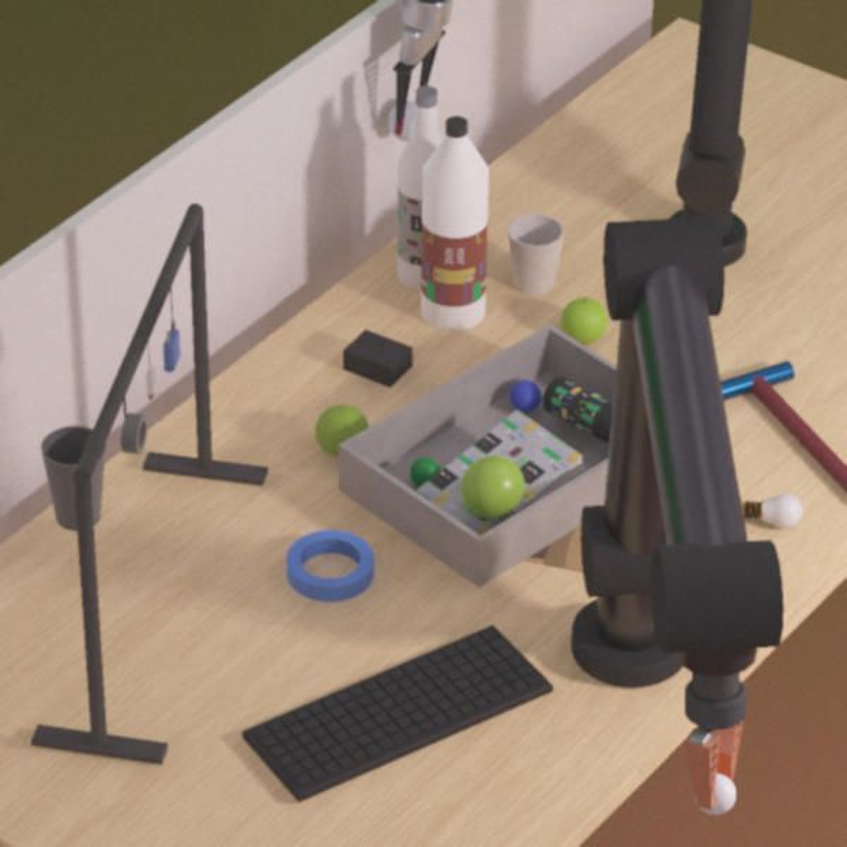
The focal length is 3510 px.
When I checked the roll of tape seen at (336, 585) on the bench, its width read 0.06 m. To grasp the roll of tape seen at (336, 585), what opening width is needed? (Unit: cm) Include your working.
Actual size ≈ 6.0 cm (your figure)
No estimate is needed, so the answer is 6.0 cm.
